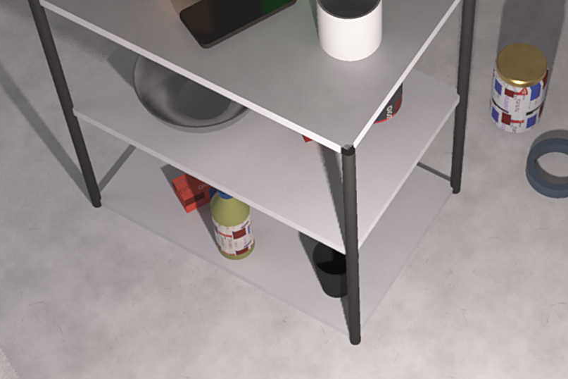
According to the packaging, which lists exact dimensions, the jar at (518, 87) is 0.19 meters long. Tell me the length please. 0.19 meters end to end.
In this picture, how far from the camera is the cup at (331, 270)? Depth: 2.98 meters.
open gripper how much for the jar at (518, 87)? 0.11 meters wide.
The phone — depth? The camera is 2.49 meters from the phone.
